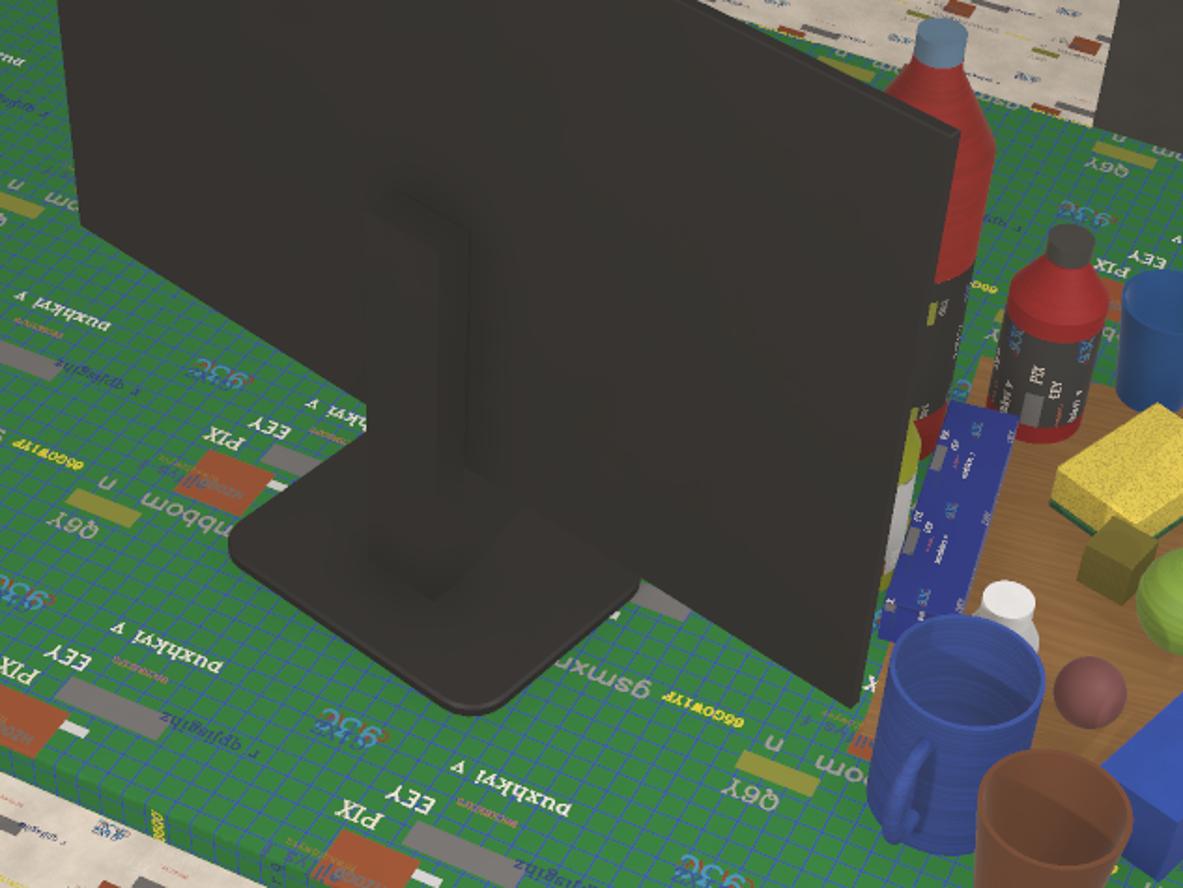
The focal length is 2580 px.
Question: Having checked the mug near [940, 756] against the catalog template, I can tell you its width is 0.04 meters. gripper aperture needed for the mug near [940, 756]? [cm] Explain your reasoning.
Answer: Physical span: about 4.0 cm (from the question)
Answer: 4.0 cm
